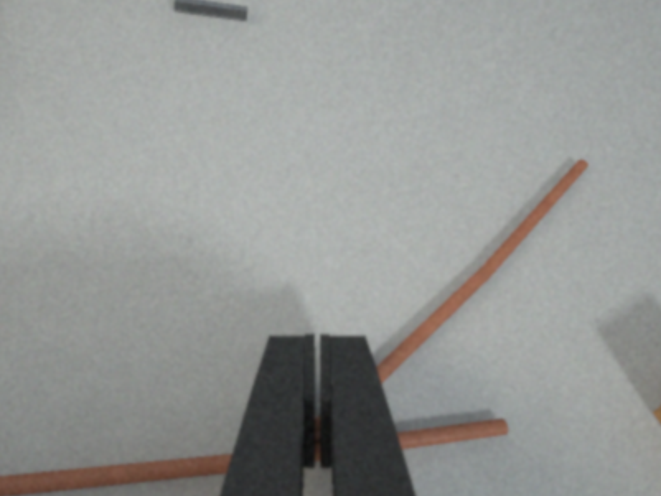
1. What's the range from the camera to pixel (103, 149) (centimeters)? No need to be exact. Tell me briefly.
13cm from the camera.
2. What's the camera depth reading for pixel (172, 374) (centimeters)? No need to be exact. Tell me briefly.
11cm from the camera.
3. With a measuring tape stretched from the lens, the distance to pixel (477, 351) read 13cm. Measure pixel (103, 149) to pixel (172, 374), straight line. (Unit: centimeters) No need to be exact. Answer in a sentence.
I get 6cm.
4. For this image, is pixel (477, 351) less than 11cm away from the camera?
No
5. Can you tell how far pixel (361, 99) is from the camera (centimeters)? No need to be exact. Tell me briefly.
16cm.
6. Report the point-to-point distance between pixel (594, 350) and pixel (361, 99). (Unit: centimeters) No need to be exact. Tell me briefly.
Straight line: 9cm.
